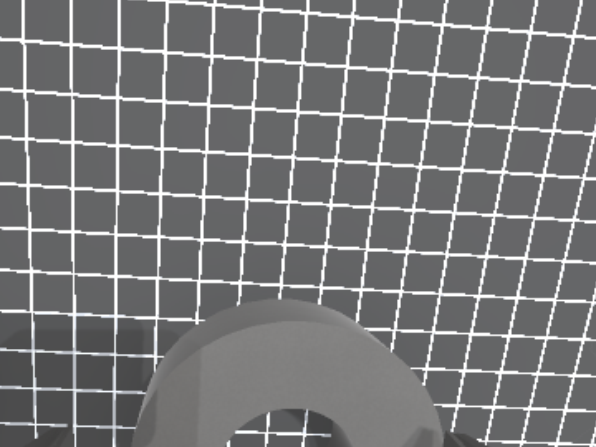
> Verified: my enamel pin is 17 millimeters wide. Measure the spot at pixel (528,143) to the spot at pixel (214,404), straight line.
Approximately 97 millimeters.
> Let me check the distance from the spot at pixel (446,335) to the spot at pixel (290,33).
Approximately 83 millimeters.
